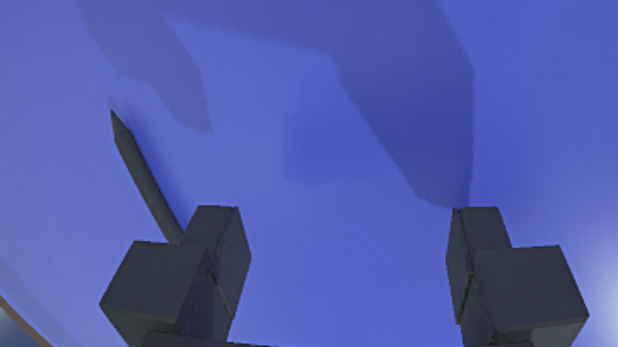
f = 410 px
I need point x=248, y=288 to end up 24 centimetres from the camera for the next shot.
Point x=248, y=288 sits 19.7 centimetres from the camera.
